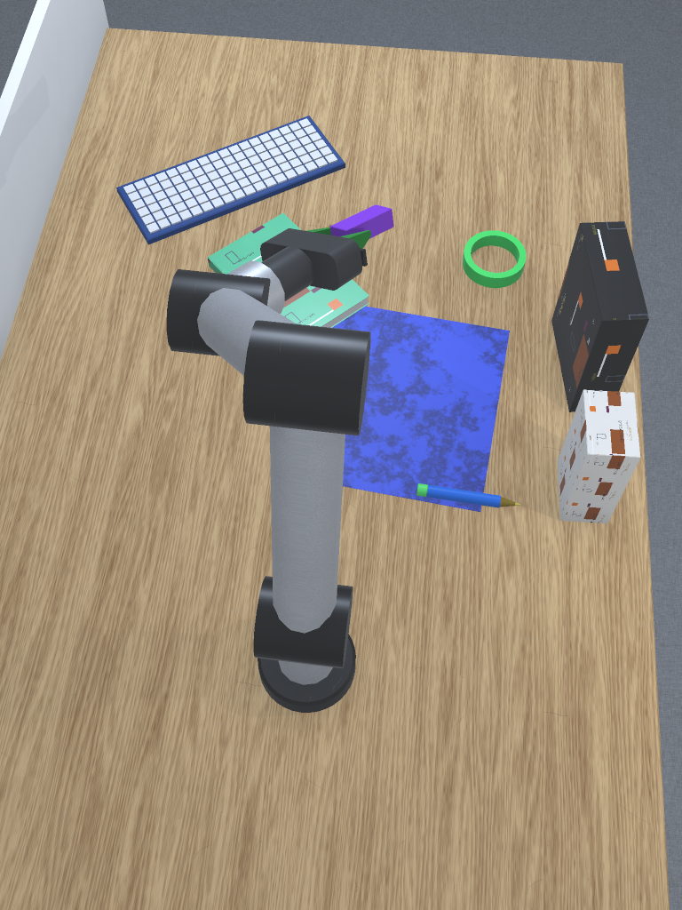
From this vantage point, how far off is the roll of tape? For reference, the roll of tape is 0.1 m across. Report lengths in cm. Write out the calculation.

Real span = 10.0 cm (from the question)
Opposite edges: (463, 252), (524, 266)
Span in the image = √((524 - 463)² + (266 - 252)²) = 63 px
Focal length ≈ 1050 px
Distance = focal length · real span / span in the image = 1050 · 10.0 / 63 = 166.7 cm
